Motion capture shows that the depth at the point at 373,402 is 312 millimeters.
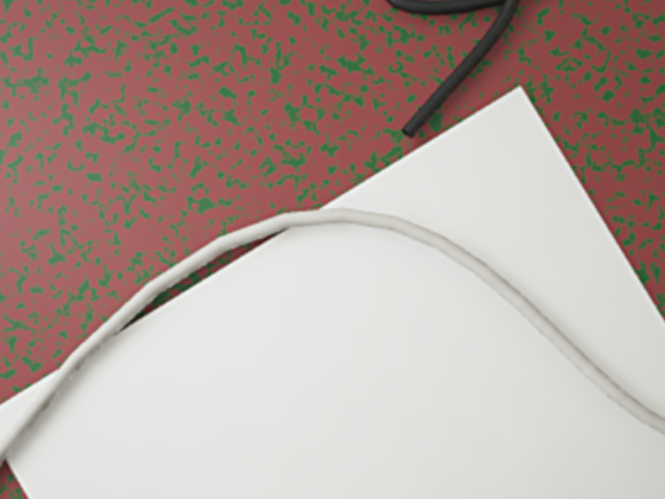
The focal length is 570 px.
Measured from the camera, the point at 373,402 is 312 millimeters away.
